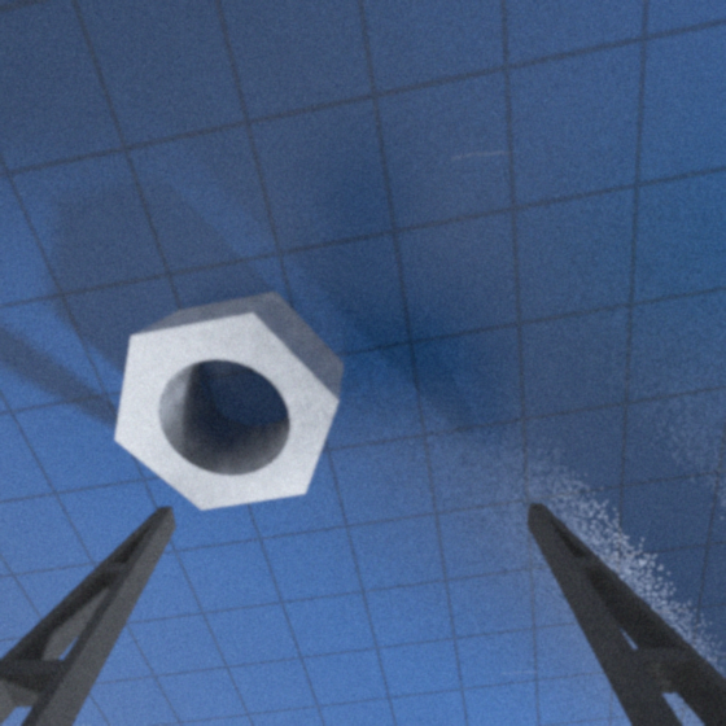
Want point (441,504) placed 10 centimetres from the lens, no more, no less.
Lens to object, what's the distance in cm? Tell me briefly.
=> Roughly 10.9 centimetres from the viewpoint.
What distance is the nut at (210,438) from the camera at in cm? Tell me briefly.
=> Somewhere near 9 centimetres.
